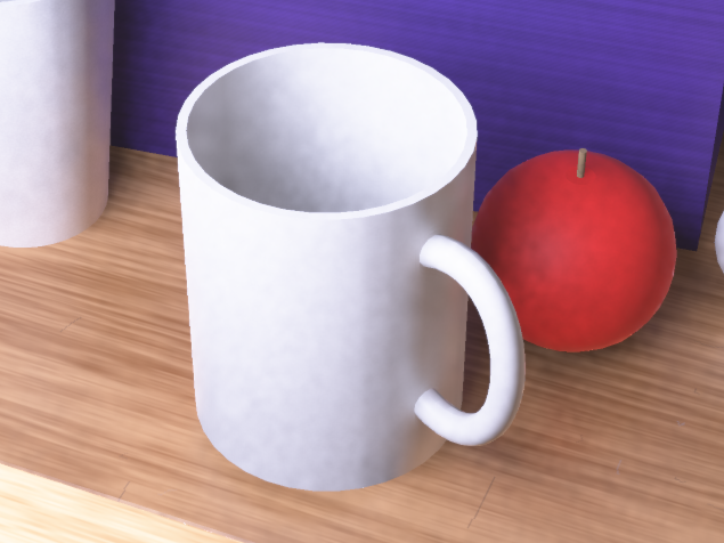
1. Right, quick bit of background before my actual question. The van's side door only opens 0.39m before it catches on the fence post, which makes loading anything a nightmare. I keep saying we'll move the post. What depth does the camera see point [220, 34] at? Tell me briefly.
0.66m or so.
